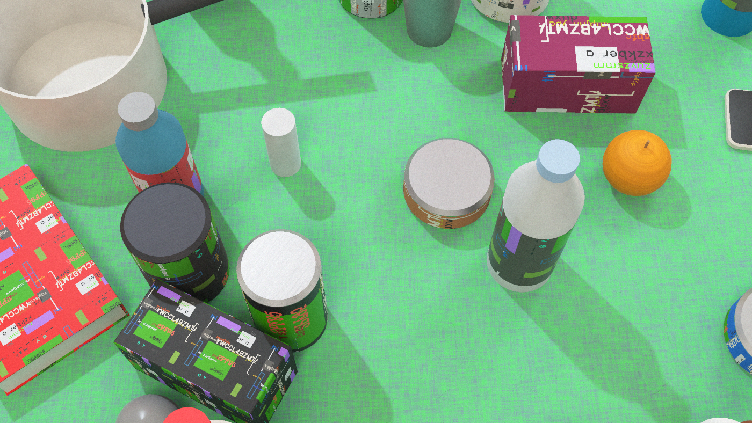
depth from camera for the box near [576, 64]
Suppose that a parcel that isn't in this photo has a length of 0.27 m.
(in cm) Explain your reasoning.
Real span ≈ 9.5 cm
Endpoints: (577, 112), (579, 16)
Apparent span = √((579 - 577)² + (112 - 16)²) = 96 px
Focal length ≈ 860 px
Depth = focal length · real span / apparent span = 860 · 9.5 / 96 = 85.1 cm
